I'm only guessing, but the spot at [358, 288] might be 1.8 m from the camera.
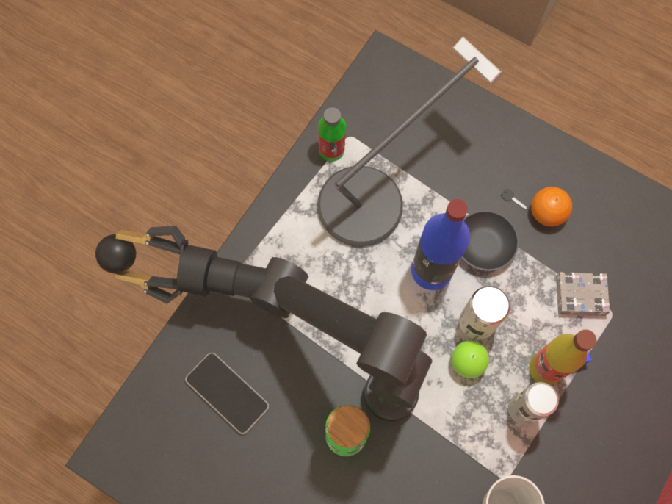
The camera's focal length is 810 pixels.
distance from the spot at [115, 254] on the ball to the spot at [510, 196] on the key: 0.72 m
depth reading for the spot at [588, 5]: 2.64 m
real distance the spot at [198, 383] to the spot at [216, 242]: 1.01 m
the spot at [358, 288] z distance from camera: 1.46 m
